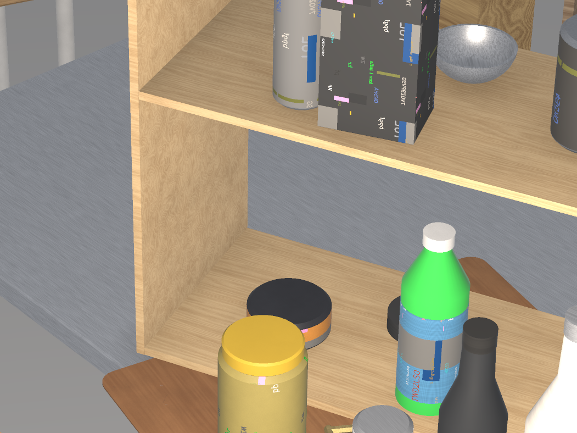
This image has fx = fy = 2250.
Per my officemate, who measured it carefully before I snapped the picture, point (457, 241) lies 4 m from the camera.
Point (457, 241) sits 4 m from the camera.
